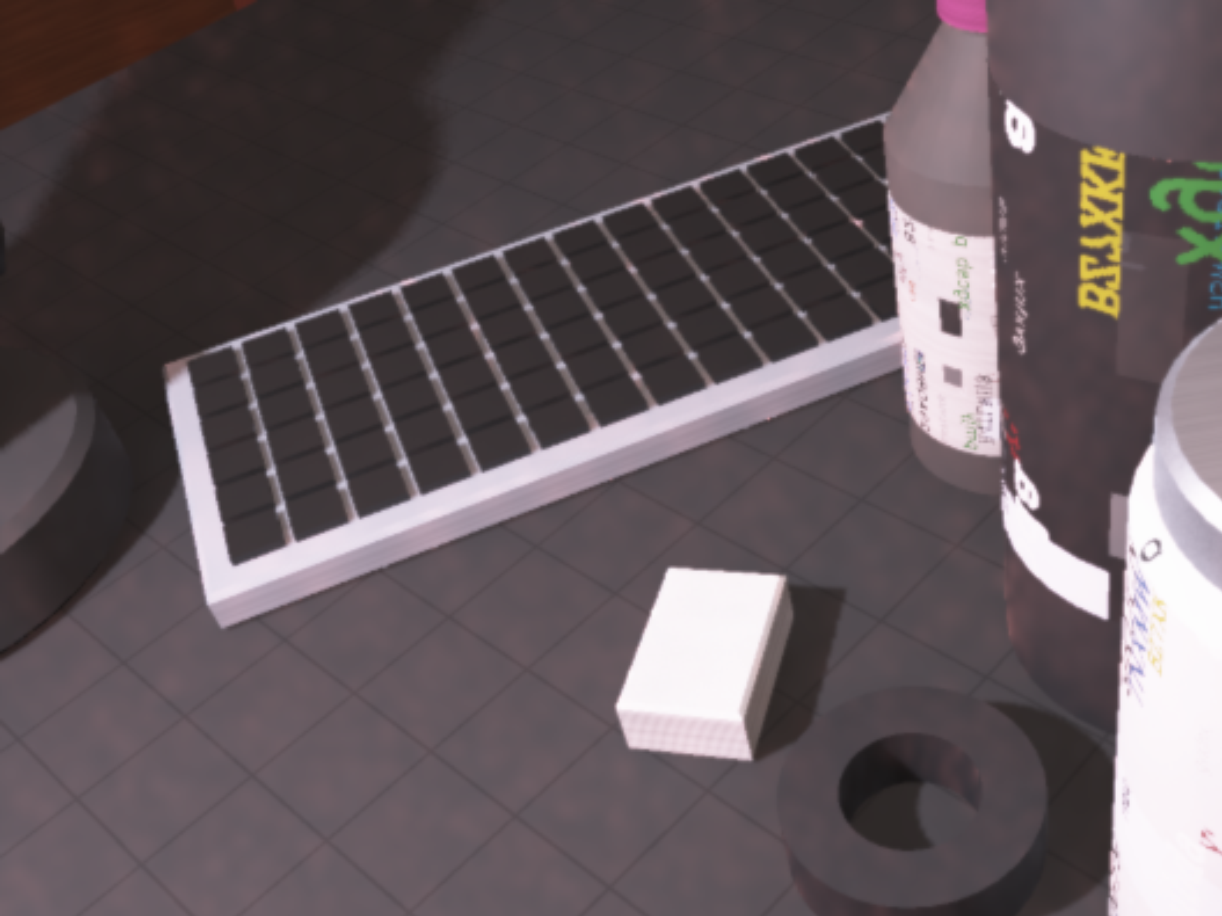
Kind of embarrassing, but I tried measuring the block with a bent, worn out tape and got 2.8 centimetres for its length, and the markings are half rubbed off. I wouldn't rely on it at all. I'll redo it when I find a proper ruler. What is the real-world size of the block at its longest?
Approximately 5 centimetres.
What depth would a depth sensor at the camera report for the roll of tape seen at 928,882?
Approximately 30.6 centimetres.
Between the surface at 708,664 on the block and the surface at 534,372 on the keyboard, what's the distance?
Approximately 14.7 centimetres.
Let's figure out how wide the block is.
Approximately 3.5 centimetres.
